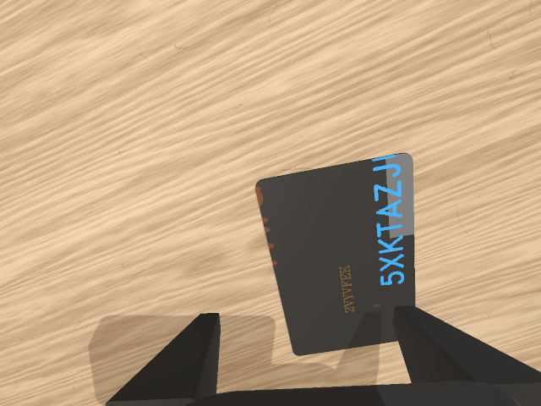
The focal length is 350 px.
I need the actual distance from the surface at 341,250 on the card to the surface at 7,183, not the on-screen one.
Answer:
I get 120 mm.
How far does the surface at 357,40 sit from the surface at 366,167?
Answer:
Approximately 39 mm.
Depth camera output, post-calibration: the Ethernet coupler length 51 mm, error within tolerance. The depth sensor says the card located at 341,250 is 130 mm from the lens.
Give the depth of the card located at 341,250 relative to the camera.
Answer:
It's 130 mm, as stated.
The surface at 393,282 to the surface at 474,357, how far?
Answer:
It comes to 52 mm.
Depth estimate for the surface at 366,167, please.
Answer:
Depth: 116 mm.
